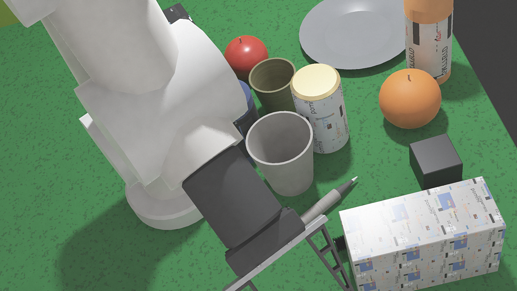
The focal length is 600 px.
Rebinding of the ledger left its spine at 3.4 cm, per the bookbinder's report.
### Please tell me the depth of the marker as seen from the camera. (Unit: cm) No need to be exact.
79 cm.

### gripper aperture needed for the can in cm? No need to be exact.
6 cm.

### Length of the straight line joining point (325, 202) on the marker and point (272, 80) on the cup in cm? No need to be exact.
22 cm.

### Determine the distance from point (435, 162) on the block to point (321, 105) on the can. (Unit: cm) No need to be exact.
16 cm.

